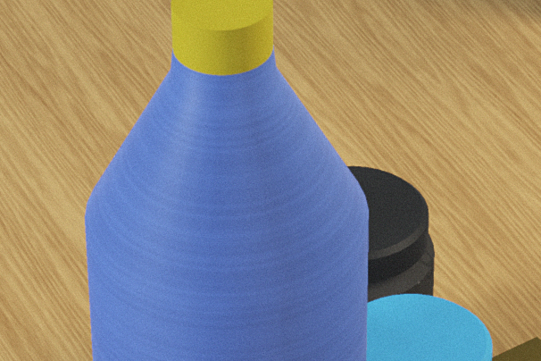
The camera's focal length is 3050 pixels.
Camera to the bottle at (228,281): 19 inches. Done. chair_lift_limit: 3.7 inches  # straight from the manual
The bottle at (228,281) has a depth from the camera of 19 inches.
